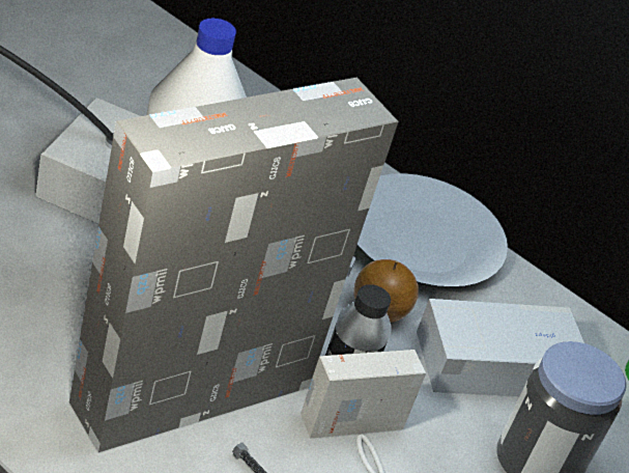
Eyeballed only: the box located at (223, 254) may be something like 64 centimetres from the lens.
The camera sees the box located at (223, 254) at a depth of 106 centimetres.
